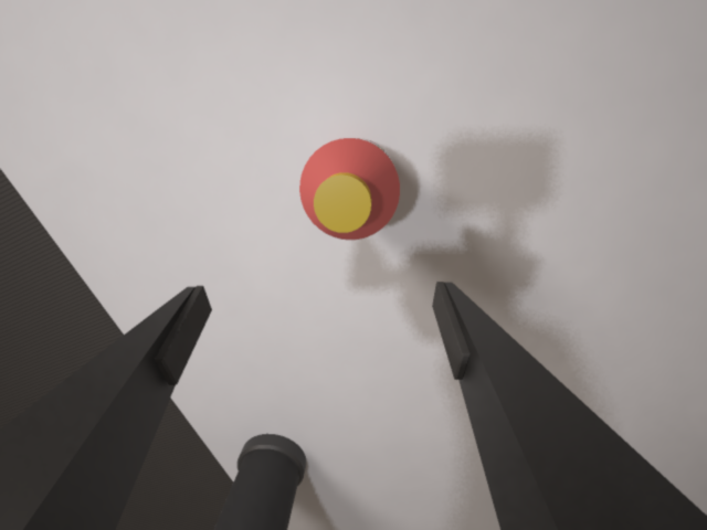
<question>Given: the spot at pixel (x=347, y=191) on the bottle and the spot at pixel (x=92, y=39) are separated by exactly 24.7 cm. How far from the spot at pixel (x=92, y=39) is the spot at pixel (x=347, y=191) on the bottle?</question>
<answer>According to the information above, 24.7 cm.</answer>
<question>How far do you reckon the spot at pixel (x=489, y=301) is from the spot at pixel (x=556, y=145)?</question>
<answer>Straight line: 13.2 cm.</answer>
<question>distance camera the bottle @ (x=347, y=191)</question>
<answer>That's 14.2 cm.</answer>
